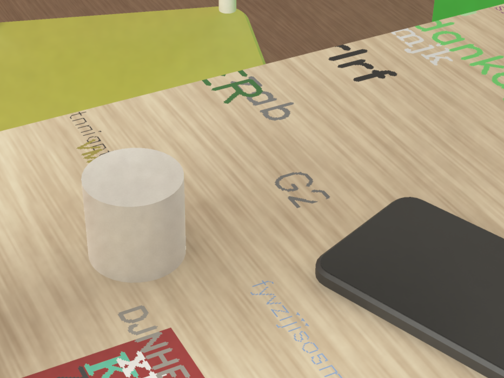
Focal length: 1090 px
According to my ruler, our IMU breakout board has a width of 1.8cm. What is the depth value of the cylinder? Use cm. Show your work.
Real size ≈ 4.3 cm
Edges: (85, 219), (184, 211)
Size in pixels = √((184 − 85)² + (219 − 211)²) = 99 px
Distance from the camera = focal length × real size / size in pixels = 1090 × 4.3 / 99 = 47.3 cm
